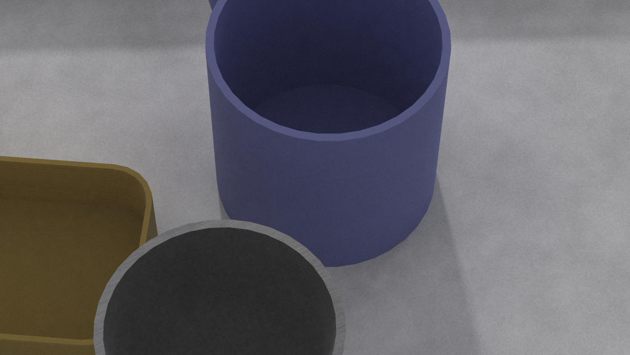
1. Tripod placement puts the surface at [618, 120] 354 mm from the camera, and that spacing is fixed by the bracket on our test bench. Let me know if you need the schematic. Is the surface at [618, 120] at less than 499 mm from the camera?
Yes
